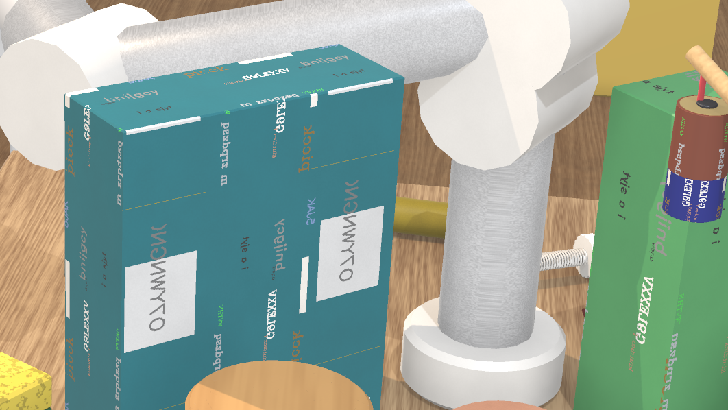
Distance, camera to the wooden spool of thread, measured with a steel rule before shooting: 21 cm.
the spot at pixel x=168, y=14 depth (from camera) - 398 cm
